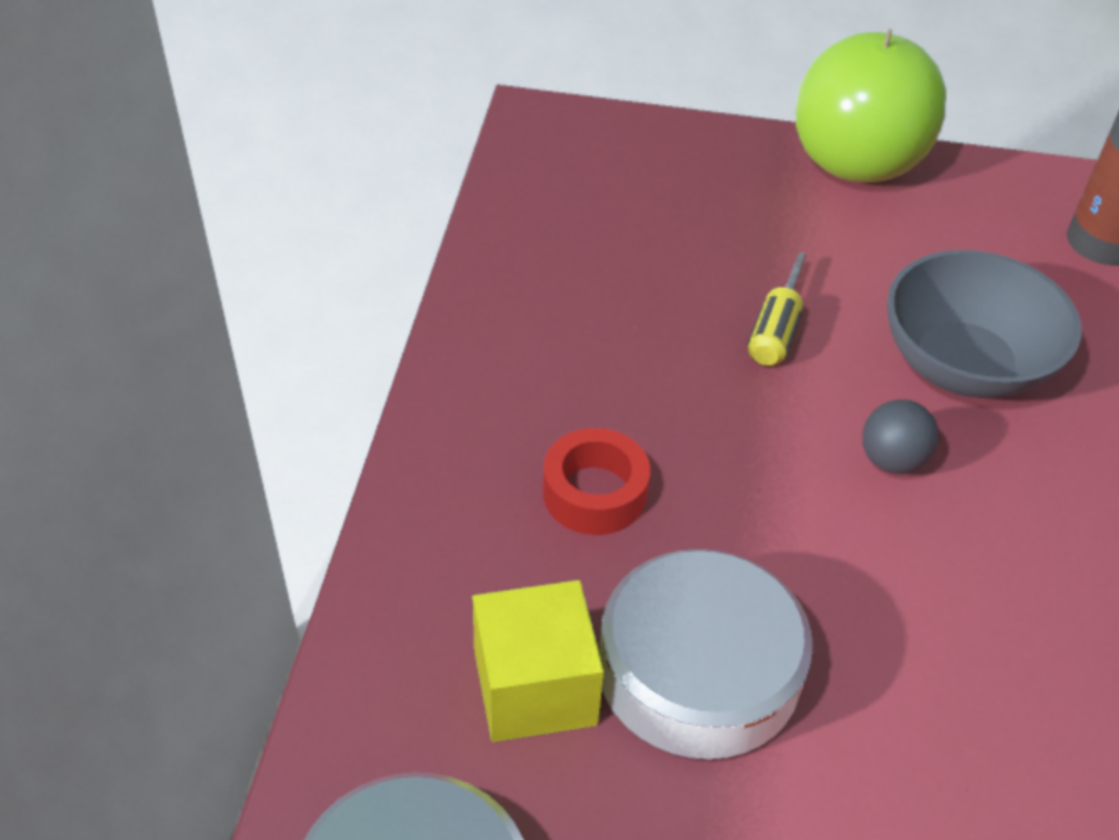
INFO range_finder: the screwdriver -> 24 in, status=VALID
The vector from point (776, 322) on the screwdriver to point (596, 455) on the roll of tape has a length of 4 in.
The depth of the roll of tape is 22 in.
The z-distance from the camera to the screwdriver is 24 in.
